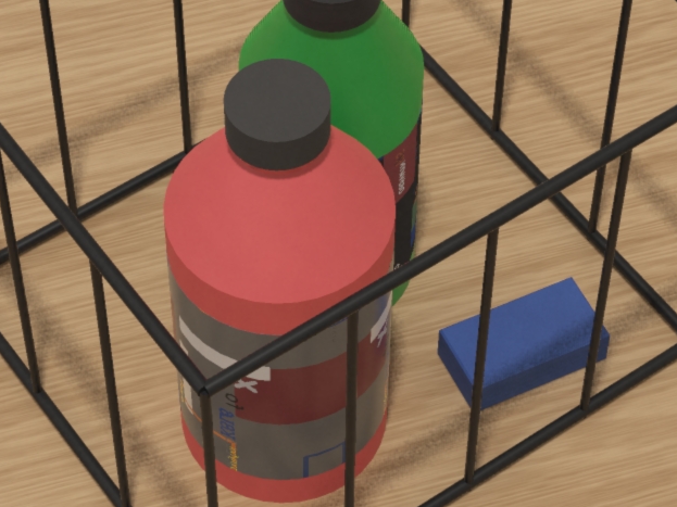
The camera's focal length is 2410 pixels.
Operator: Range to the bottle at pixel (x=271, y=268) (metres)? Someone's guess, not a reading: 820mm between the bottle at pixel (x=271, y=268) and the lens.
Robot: 0.688 metres
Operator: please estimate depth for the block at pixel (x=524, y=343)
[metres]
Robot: 0.804 metres
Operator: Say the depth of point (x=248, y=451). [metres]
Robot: 0.763 metres
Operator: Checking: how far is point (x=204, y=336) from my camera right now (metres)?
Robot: 0.721 metres
